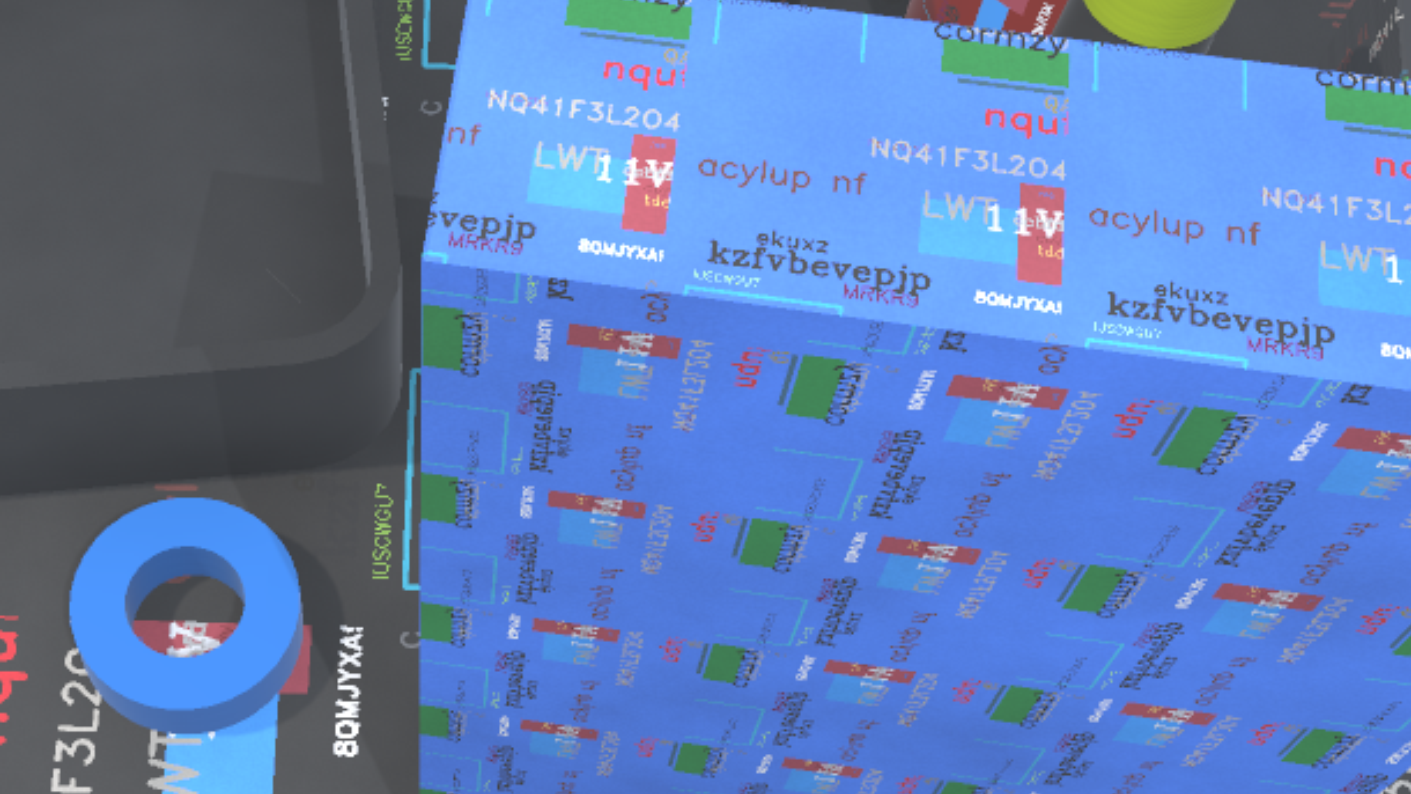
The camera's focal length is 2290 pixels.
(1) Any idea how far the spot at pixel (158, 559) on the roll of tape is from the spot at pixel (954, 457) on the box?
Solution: approximately 0.299 m
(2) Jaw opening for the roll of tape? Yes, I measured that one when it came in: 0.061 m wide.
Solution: 0.061 m
